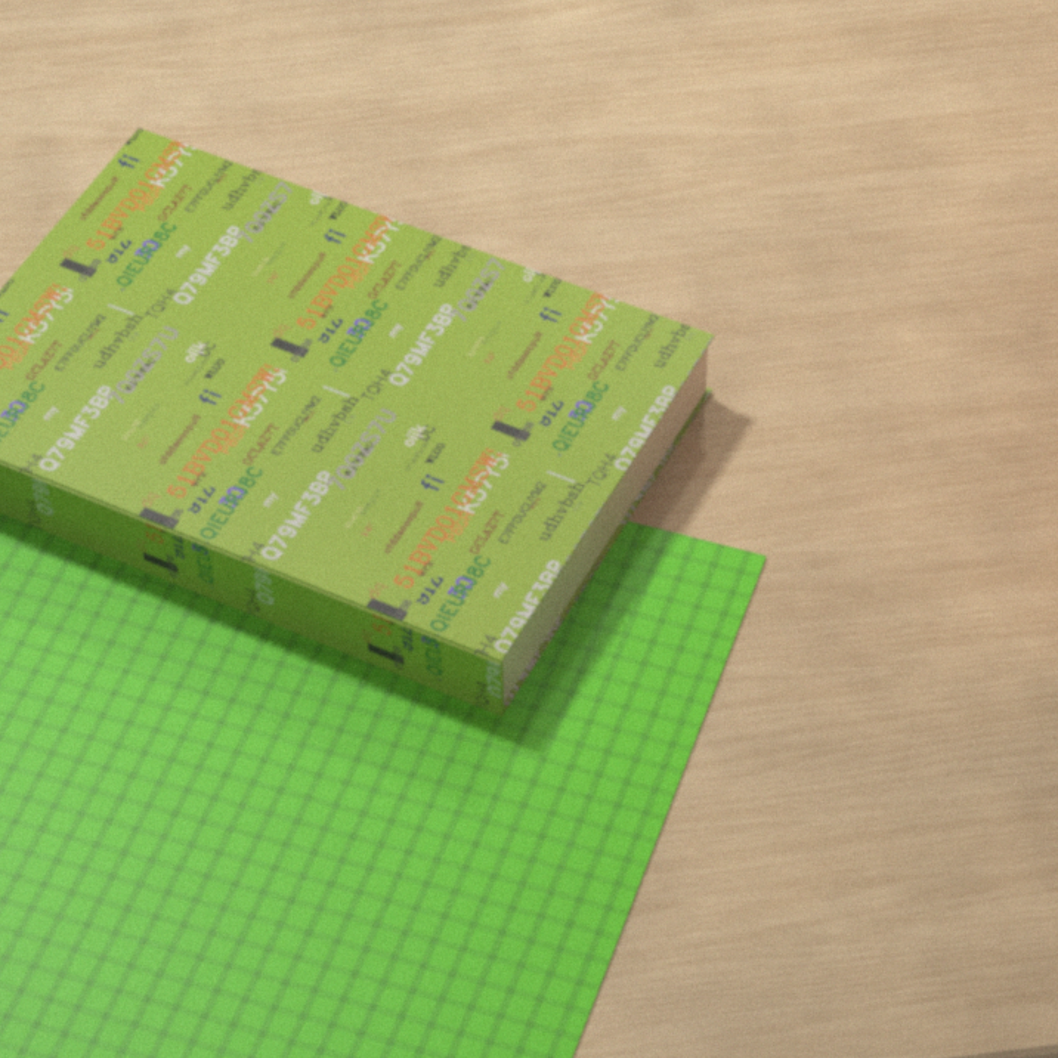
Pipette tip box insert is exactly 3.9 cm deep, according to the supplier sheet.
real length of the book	25.1 cm
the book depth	119.2 cm
